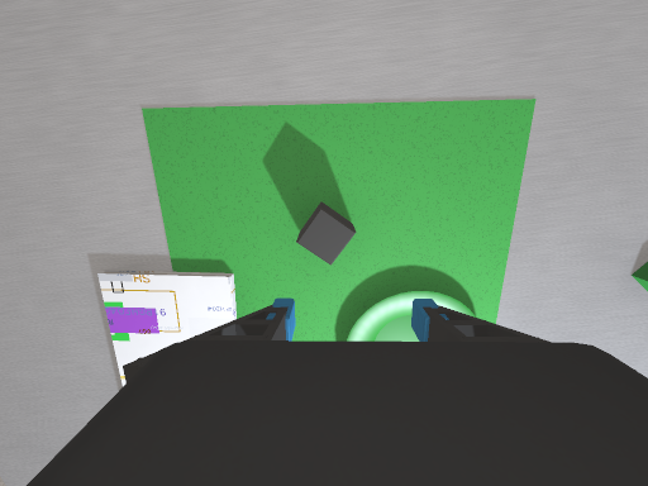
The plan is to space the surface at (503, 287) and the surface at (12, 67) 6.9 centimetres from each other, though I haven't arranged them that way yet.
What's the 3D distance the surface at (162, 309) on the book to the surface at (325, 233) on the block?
19.8 centimetres
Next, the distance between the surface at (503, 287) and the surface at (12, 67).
51.1 centimetres
